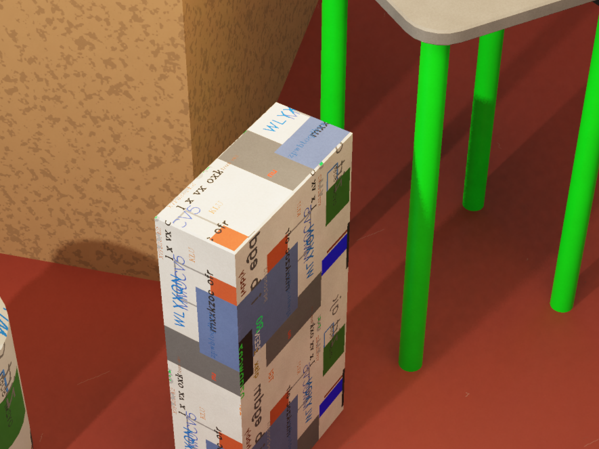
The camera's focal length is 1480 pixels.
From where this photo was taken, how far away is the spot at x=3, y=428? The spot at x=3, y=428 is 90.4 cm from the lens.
90.4 cm.
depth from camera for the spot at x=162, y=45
94.5 cm.
